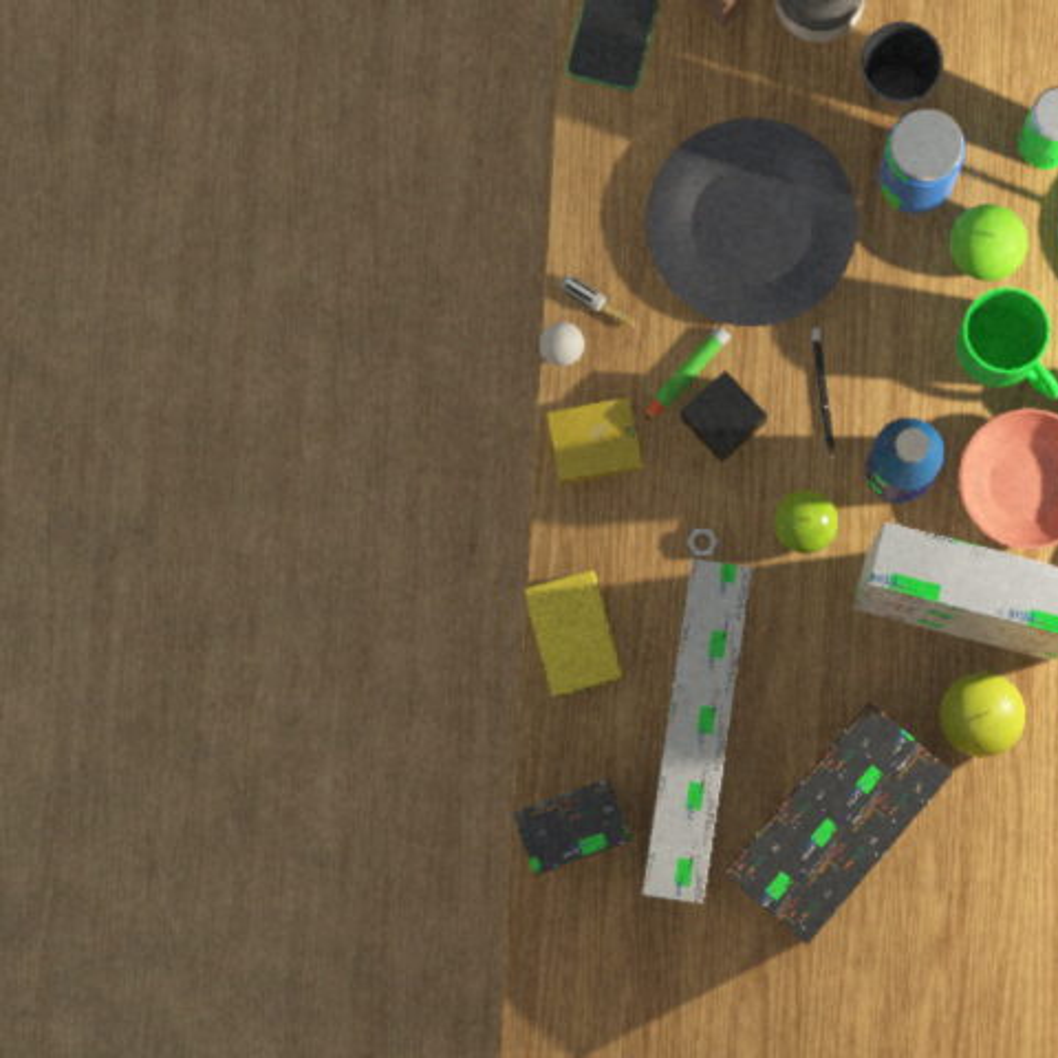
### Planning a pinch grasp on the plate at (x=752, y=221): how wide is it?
0.2 m.

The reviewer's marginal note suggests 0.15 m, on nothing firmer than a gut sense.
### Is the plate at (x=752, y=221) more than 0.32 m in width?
Nope.

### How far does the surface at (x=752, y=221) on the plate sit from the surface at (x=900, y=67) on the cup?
0.21 m.

